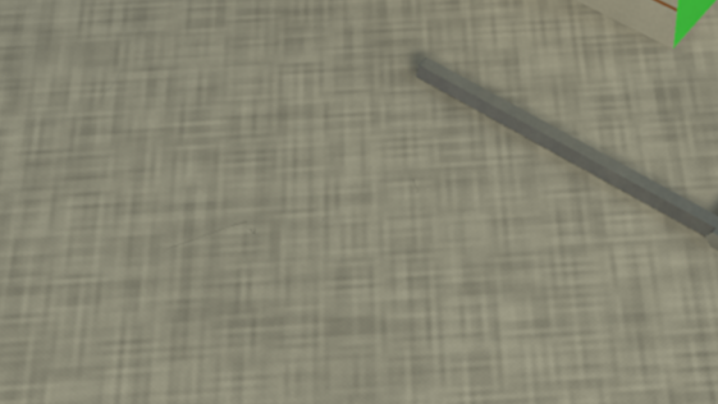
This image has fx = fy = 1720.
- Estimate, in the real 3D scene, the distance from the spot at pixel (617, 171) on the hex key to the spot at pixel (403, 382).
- 68 mm.
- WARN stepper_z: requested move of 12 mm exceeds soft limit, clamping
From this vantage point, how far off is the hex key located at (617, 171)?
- 373 mm.
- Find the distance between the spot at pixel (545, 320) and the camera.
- 356 mm.
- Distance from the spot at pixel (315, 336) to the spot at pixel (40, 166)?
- 79 mm.
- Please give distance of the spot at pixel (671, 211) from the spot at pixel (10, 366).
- 142 mm.
